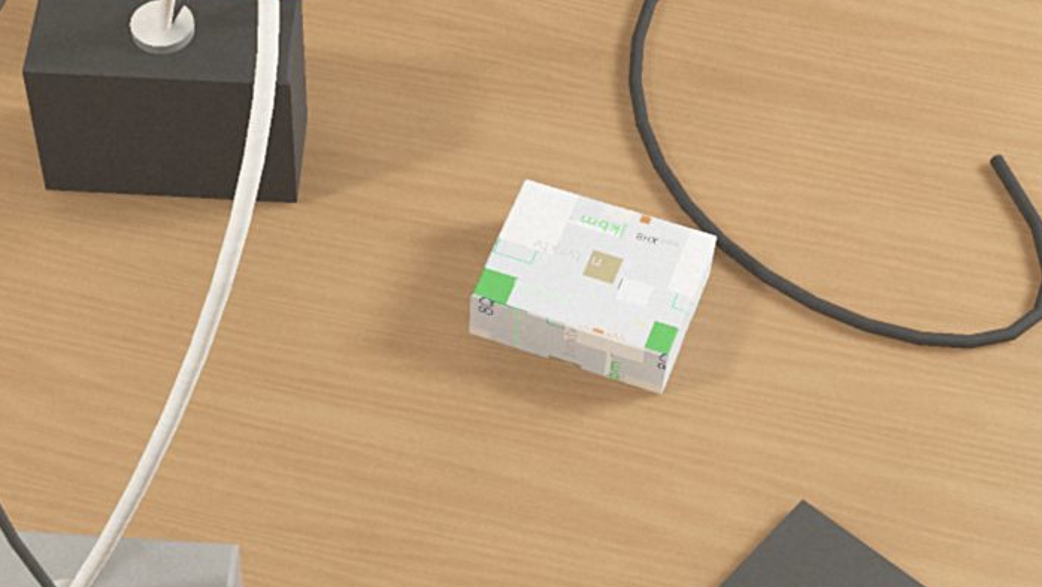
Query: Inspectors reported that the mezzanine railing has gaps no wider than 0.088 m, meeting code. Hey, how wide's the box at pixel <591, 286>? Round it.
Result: 0.09 m.
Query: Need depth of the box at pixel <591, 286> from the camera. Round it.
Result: 0.96 m.
